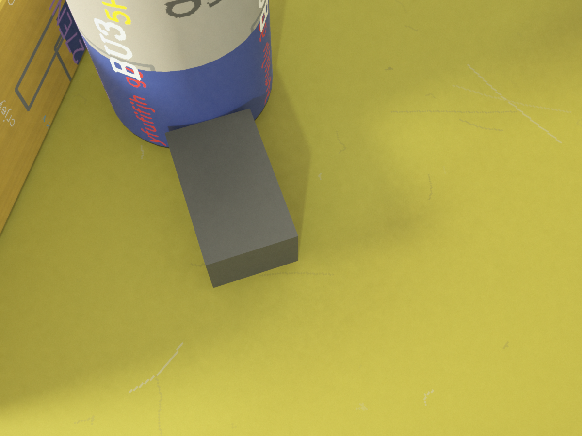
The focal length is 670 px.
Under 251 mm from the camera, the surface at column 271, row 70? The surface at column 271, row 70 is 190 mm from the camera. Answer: yes
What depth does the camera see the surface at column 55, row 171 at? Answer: That's 188 mm.
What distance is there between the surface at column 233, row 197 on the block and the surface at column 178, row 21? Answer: I get 45 mm.
